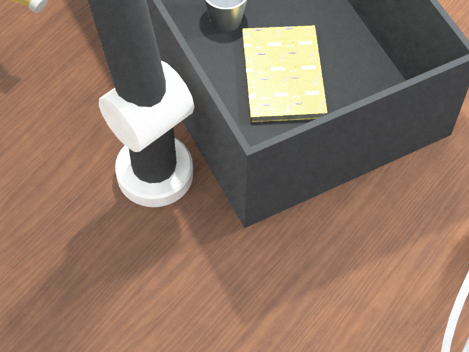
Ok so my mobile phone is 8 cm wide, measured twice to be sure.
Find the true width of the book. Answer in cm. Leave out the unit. 13
